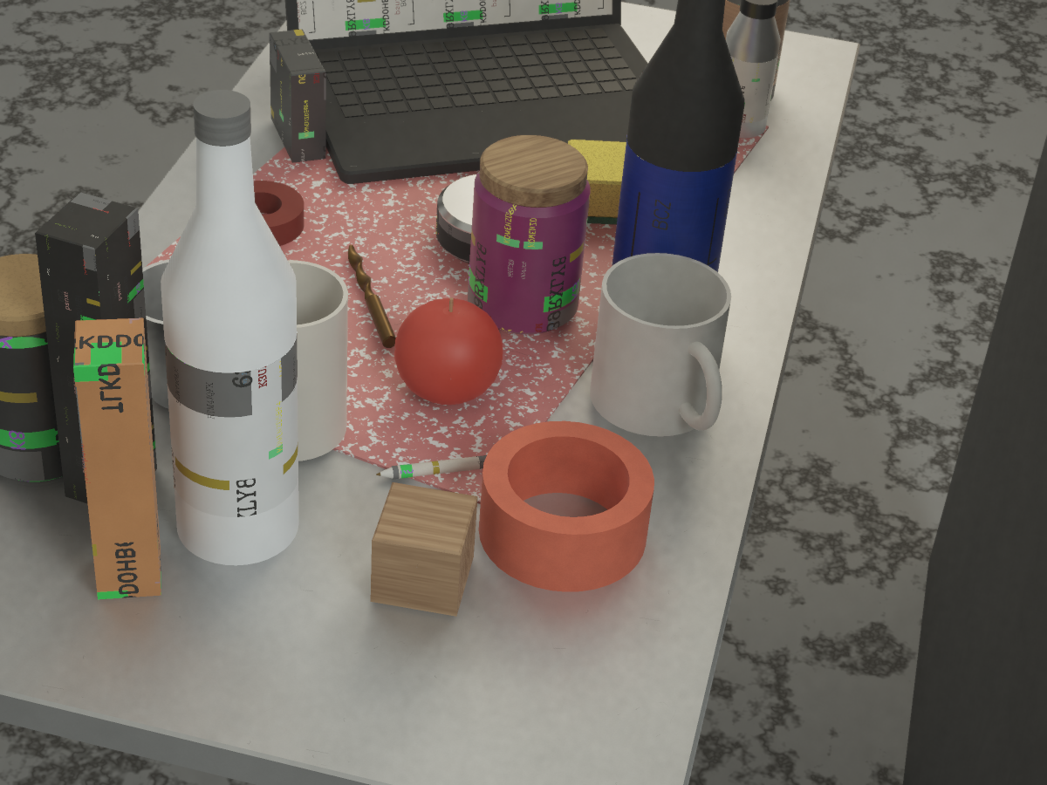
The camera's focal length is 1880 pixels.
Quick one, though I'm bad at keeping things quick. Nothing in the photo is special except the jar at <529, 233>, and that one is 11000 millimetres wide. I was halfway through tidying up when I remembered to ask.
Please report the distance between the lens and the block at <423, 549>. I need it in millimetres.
1097 millimetres

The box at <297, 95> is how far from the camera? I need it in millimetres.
1473 millimetres

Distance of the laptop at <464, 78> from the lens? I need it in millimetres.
1610 millimetres

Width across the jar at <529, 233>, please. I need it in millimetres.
It looks closer to 80 millimetres, so I'd double-check that 11000 millimetres.

